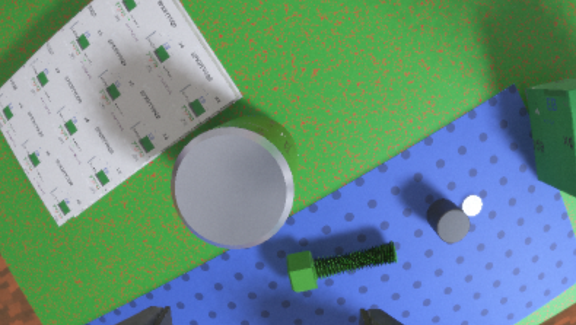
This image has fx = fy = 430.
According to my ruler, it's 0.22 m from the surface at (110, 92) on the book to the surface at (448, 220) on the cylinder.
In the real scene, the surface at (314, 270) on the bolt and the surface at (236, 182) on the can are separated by 0.102 m, point to point.
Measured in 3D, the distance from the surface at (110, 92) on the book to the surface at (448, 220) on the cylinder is 0.22 m.
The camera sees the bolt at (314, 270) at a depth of 0.264 m.
